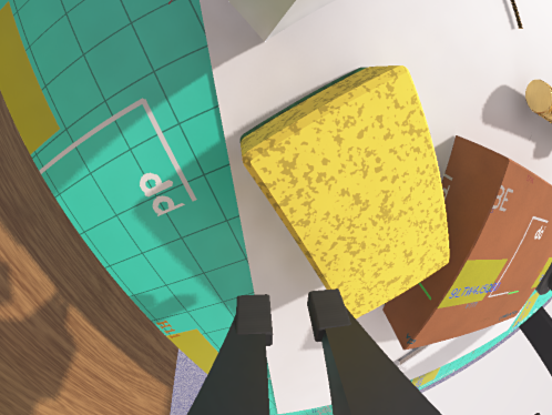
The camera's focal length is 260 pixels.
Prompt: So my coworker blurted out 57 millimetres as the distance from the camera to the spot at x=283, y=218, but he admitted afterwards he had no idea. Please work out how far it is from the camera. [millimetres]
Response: 76 millimetres.

